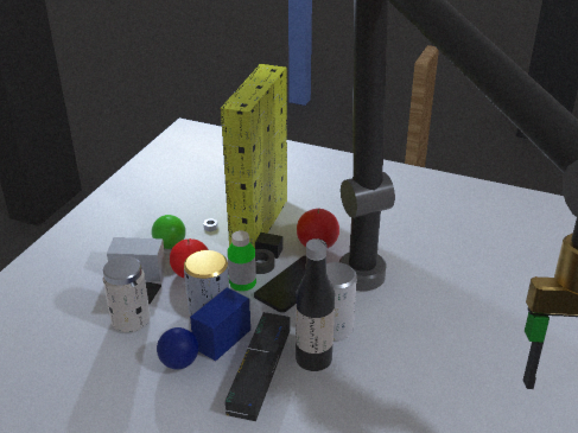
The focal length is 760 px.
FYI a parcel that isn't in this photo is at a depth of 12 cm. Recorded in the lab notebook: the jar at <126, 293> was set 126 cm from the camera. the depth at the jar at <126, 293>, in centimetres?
126 centimetres.
